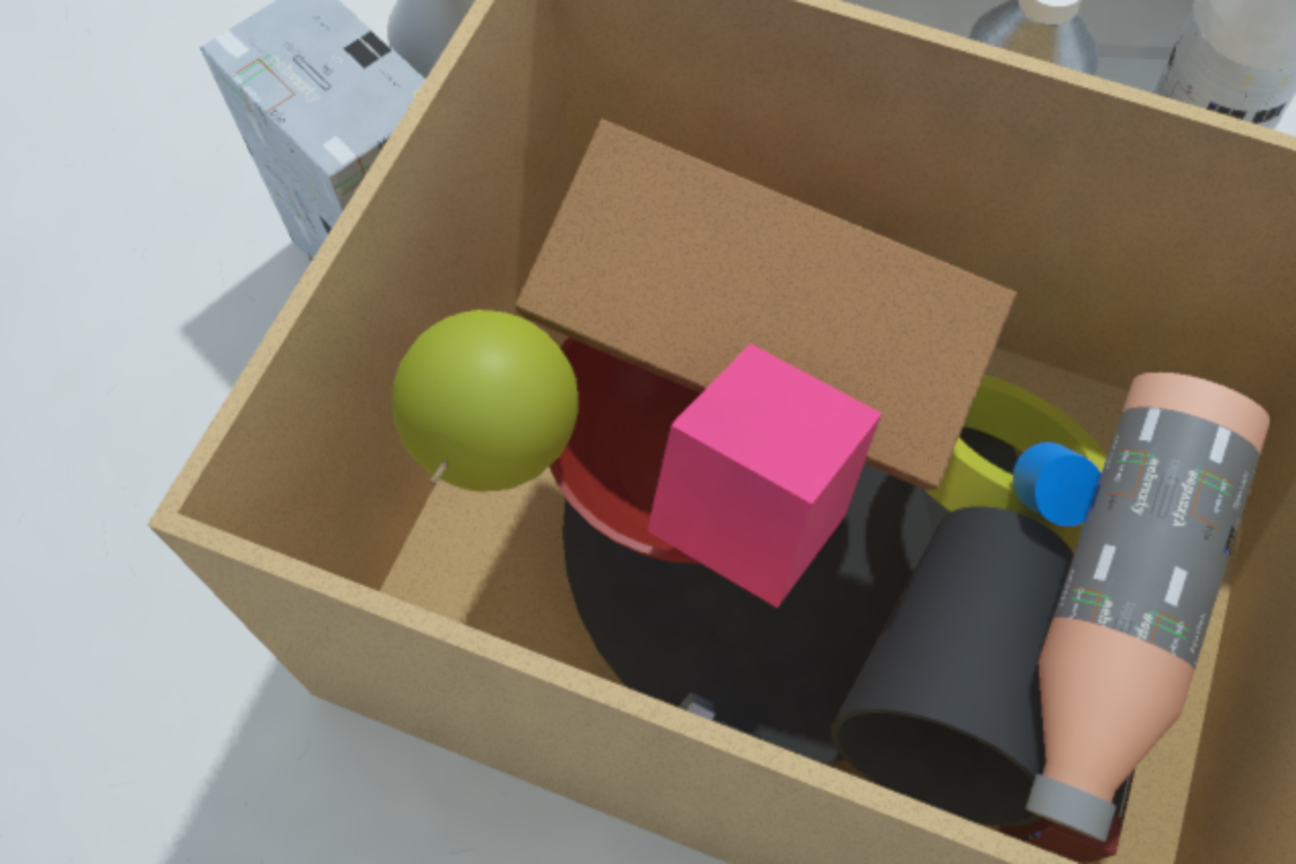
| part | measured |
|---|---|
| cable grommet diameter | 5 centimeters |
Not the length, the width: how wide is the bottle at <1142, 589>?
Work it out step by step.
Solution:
Distance ≈ 51.7 cm
Opposite edges: (1067, 582), (1206, 628)
Apparent size = sqrt((1206 - 1067)^2 + (628 - 582)^2) = 146 px
Focal length ≈ 1380 px
Physical size = distance * apparent size / focal length = 51.7 * 146 / 1380 = 5.5 cm
